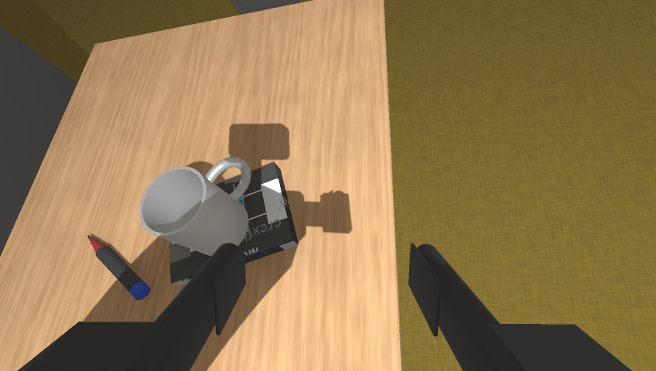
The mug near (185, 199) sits 13.6 inches from the camera.
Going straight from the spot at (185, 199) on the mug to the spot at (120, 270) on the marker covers 5.1 inches.
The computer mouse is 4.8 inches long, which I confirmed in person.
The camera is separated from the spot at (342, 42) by 18.4 inches.
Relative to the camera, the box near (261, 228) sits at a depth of 13.8 inches.
